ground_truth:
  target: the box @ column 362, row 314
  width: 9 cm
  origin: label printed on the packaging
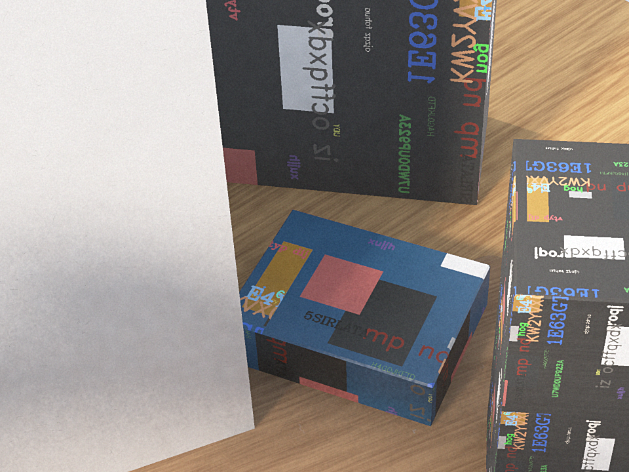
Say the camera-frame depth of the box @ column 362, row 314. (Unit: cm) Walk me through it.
Physical size = 9.0 cm (your figure)
Edges: (249, 277), (466, 347)
Size in the image = sqrt((466 - 249)^2 + (347 - 277)^2) = 228 px
Focal length ≈ 1300 px
Depth = focal length * physical size / size in the image = 1300 * 9.0 / 228 = 51.3 cm
